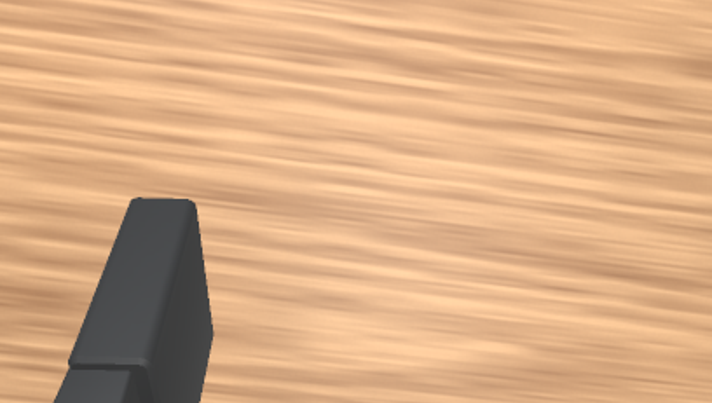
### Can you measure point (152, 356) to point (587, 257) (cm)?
~13 centimeters.

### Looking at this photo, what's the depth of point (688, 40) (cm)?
~17.9 centimeters.

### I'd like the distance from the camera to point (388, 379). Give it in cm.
~17.9 centimeters.

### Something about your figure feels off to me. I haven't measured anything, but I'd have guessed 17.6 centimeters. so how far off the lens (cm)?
~17.9 centimeters.

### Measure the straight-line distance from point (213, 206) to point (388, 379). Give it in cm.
~5.9 centimeters.

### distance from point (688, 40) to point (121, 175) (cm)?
~13.8 centimeters.

